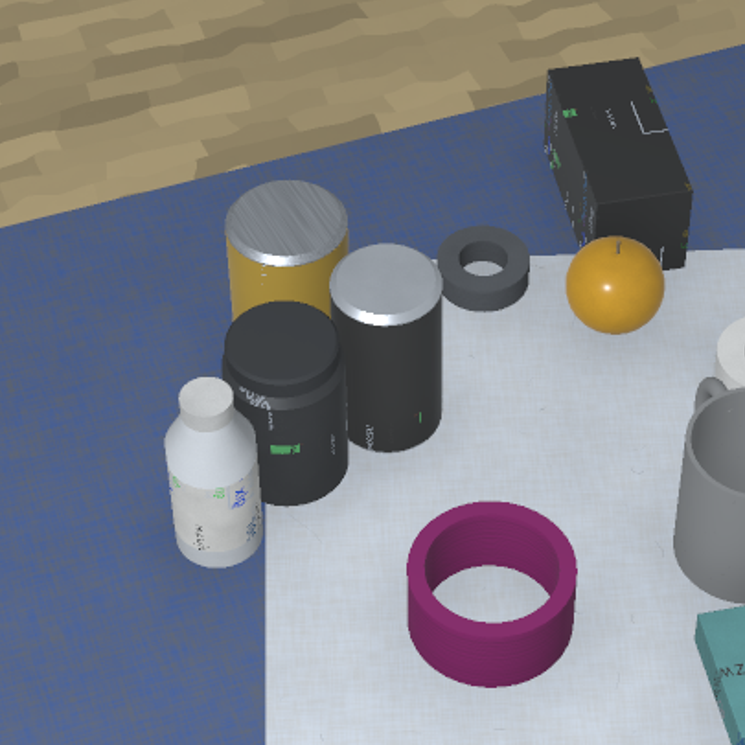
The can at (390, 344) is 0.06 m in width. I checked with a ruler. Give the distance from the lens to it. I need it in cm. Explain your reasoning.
True size = 6.0 cm (given)
Edges: (343, 347), (442, 347)
Size in the image = 442 - 343 = 99 px
Focal length ~ 2430 px
Depth = focal length * true size / size in the image = 2430 * 6.0 / 99 = 147.3 cm
